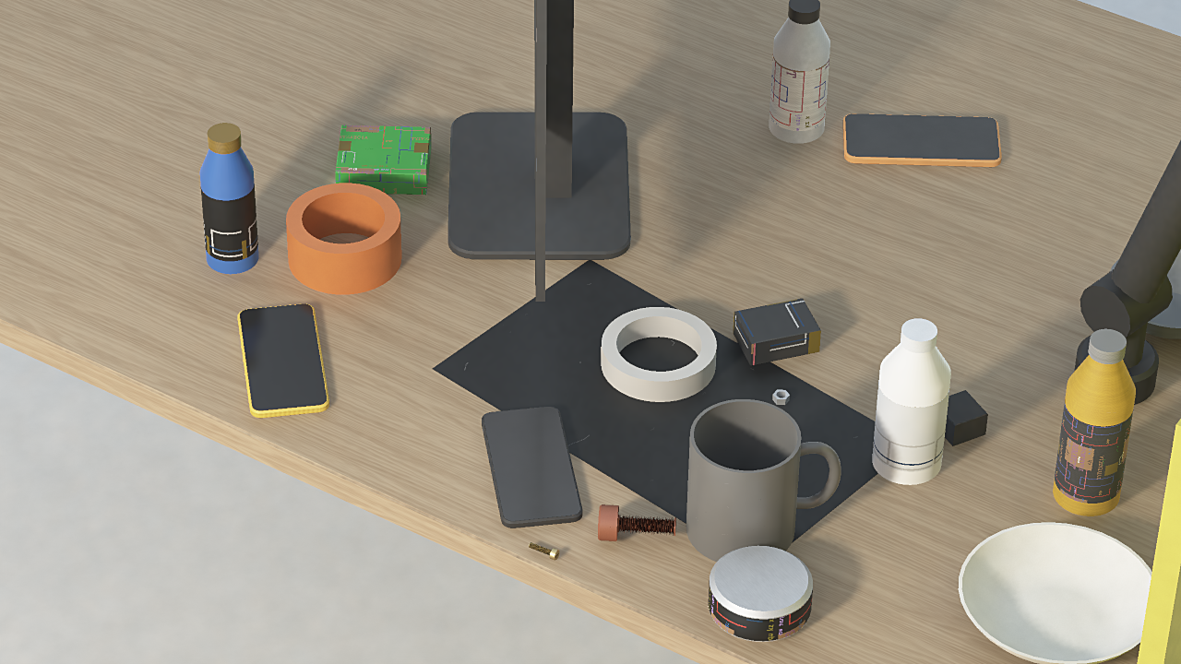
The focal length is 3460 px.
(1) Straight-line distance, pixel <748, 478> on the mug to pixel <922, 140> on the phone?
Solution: approx. 62 cm
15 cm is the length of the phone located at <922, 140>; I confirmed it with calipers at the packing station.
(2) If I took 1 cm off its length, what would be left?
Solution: 14 cm
